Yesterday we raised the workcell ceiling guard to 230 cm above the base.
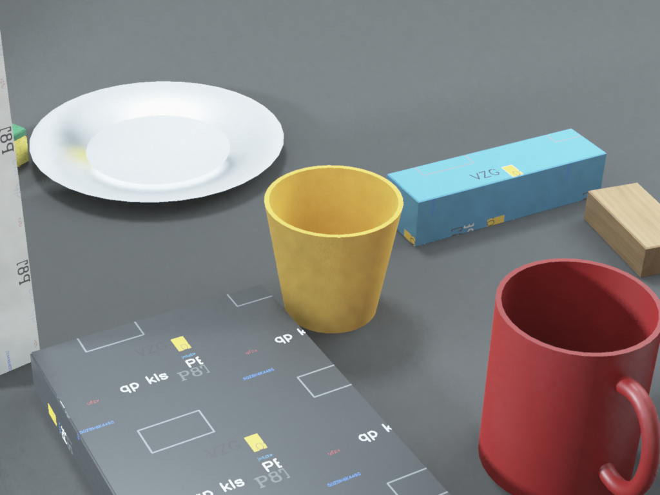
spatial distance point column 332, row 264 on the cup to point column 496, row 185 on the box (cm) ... 19
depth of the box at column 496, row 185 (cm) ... 95
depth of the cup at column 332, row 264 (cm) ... 81
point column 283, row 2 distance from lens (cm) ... 132
